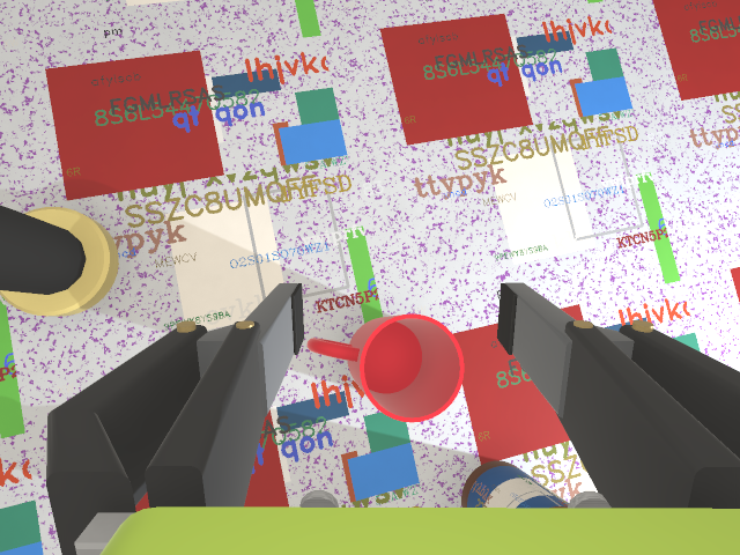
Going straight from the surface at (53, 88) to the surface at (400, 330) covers 0.376 m.
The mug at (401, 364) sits 0.398 m from the camera.
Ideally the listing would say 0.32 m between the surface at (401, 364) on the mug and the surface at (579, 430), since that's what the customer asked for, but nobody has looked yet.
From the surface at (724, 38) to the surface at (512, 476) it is 0.525 m.
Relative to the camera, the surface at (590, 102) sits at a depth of 0.457 m.
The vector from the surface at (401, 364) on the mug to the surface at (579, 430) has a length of 0.299 m.
